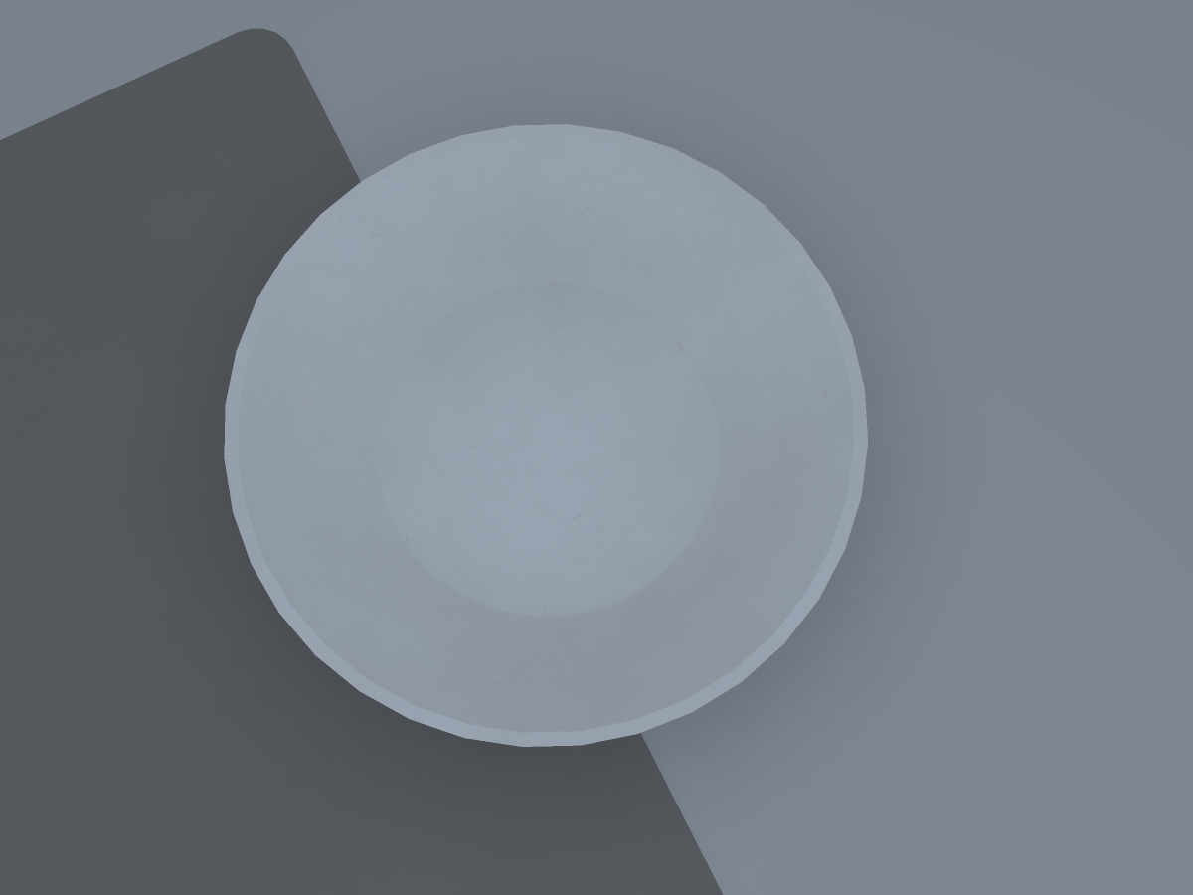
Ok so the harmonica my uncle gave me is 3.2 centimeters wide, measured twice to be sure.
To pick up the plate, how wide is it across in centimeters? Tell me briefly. Approximately 14 centimeters.
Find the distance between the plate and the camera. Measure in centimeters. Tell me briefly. Around 46.3 centimeters.
